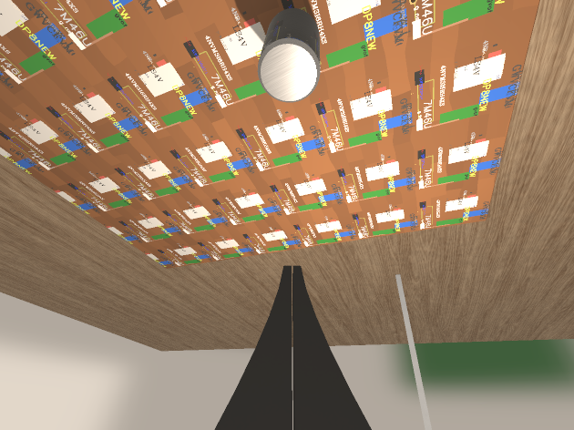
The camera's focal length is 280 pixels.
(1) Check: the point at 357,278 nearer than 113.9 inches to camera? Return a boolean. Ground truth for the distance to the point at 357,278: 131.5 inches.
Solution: False
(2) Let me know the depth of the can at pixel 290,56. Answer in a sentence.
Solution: The depth is 16.2 inches.
